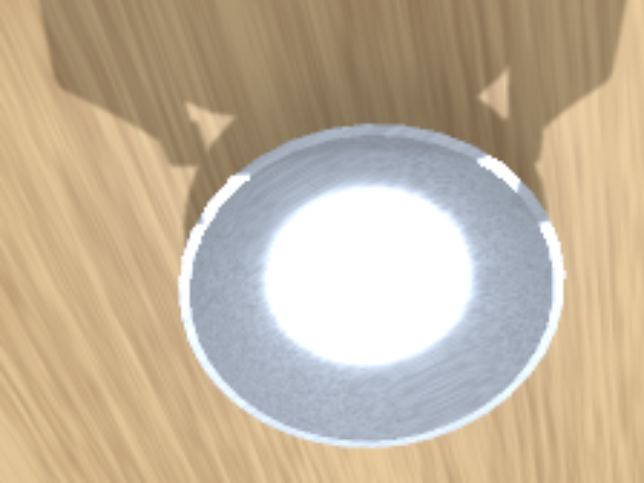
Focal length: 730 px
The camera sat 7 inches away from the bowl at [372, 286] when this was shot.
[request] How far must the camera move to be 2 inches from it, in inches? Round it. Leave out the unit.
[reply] 5
